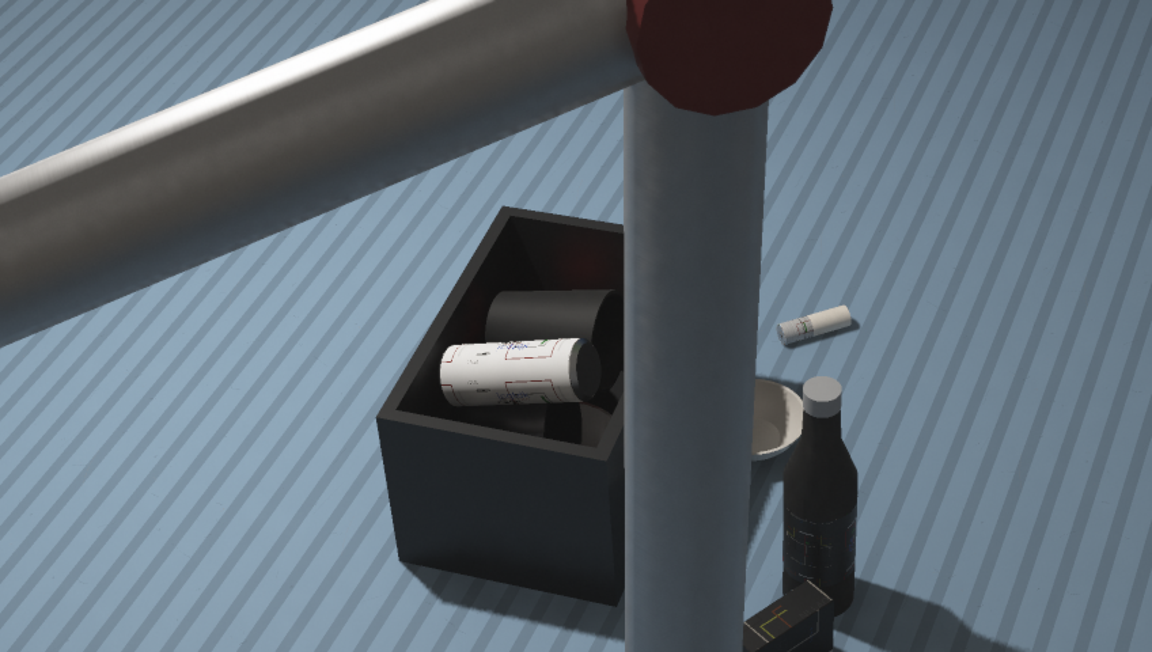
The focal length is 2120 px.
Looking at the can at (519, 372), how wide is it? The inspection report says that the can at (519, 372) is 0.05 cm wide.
I think there's been a mix-up: it looks like 0.05 meters, not 0.05 cm.

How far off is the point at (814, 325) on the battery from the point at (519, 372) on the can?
approximately 0.39 meters

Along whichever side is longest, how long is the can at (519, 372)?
approximately 0.14 meters

